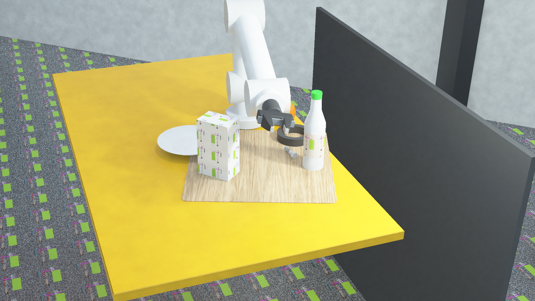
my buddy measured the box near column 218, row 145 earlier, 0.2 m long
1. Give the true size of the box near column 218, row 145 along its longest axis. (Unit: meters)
The answer is 0.2 m.
